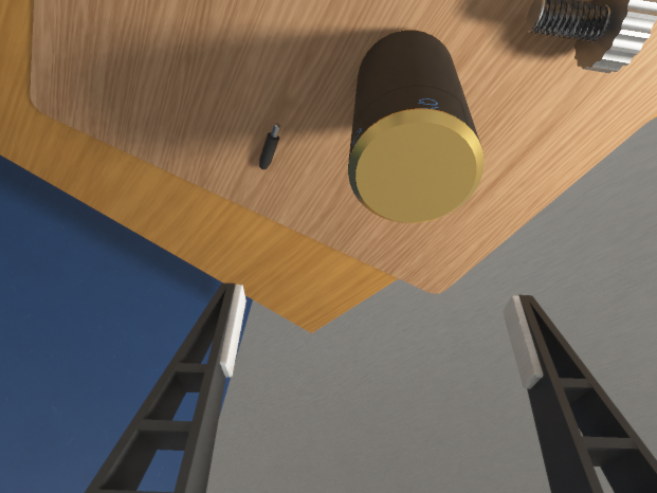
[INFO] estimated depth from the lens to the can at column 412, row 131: 19.1 cm.
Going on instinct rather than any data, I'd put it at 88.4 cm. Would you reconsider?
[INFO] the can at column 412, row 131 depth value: 19.1 cm.
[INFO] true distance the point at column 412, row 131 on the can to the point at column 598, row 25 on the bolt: 14 cm.
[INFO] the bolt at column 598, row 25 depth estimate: 23.5 cm.
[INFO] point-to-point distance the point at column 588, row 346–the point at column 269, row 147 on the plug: 175.6 cm.
